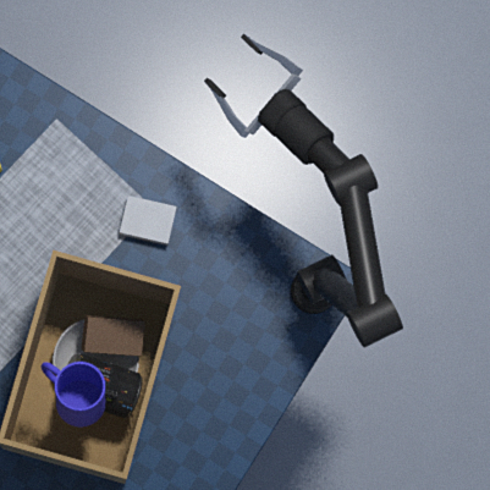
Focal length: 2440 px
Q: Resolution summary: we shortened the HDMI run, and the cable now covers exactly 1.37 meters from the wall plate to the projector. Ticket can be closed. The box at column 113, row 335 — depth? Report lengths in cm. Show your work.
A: True span ≈ 9.3 cm
Endpoints: (83, 333), (142, 337)
Span in pixels = sqrt((142 - 83)^2 + (337 - 333)^2) = 59 px
Distance from the camera = focal length * true span / span in pixels = 2440 * 9.3 / 59 = 384.6 cm
